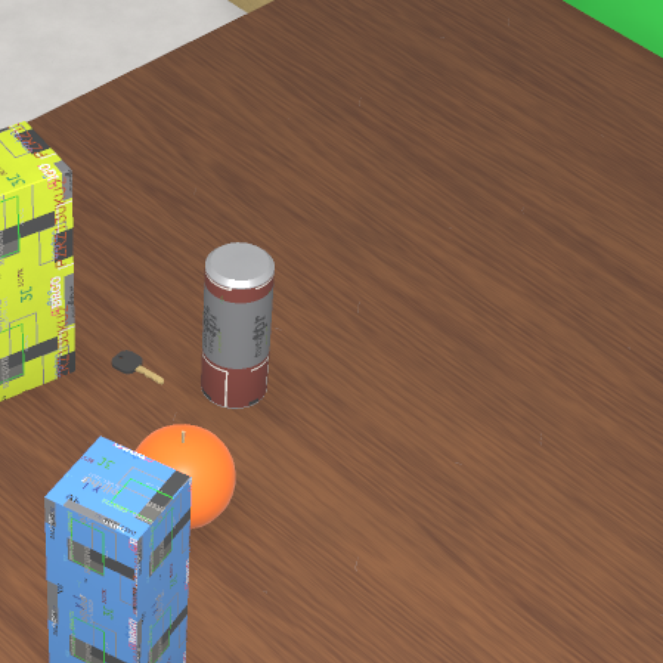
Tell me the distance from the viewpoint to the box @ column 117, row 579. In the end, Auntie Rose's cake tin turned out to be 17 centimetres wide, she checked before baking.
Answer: ~147 centimetres
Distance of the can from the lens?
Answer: ~174 centimetres
